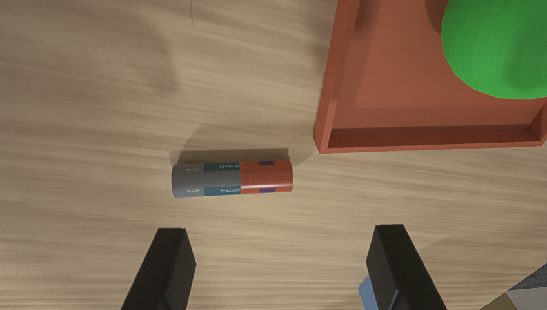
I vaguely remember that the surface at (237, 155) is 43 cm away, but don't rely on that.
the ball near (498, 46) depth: 9.6 cm
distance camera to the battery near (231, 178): 16.1 cm
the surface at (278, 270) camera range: 25.8 cm
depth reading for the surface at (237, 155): 17.2 cm
